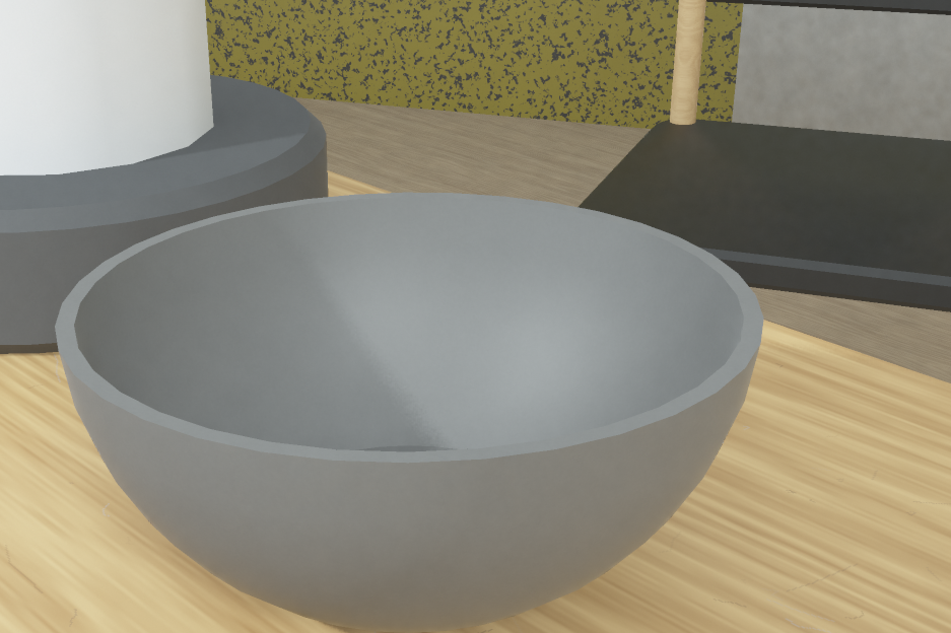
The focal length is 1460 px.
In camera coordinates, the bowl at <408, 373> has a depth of 28.9cm.
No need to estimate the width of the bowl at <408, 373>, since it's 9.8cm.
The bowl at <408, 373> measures 9.8cm across.
